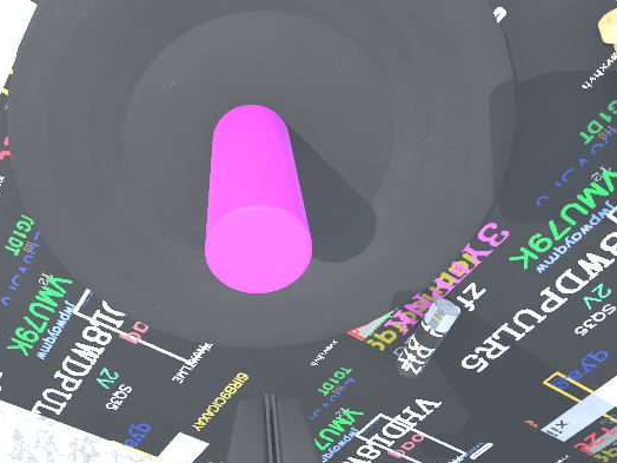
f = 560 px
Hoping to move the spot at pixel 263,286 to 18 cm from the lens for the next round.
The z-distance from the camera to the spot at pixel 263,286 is 18.8 cm.
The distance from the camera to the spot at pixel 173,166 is 25.7 cm.
